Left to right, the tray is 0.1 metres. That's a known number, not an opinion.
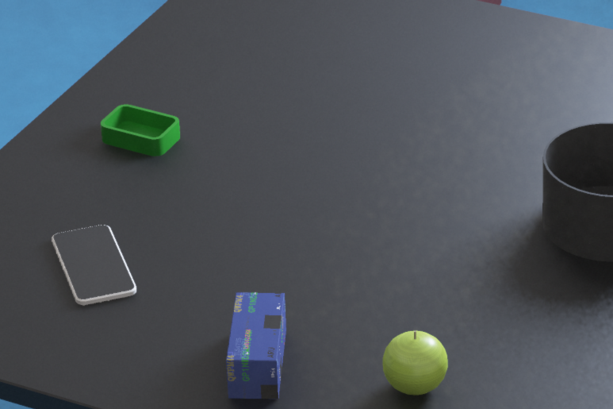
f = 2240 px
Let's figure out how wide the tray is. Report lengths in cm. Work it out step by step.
Physical size ≈ 10.0 cm (from the question)
No estimate is needed, so the answer is 10.0 cm.
